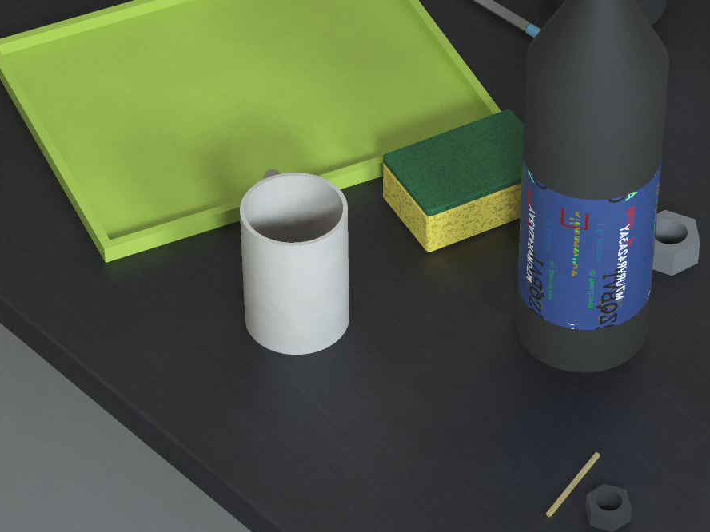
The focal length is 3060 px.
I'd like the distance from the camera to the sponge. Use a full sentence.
The sponge sits 2.1 metres from the camera.
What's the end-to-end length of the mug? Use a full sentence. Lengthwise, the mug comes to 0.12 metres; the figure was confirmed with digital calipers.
The longest visible dimension of the mug is 0.12 metres.
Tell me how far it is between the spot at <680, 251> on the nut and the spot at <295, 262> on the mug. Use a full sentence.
A string stretched from the spot at <680, 251> on the nut to the spot at <295, 262> on the mug would measure 0.27 metres.
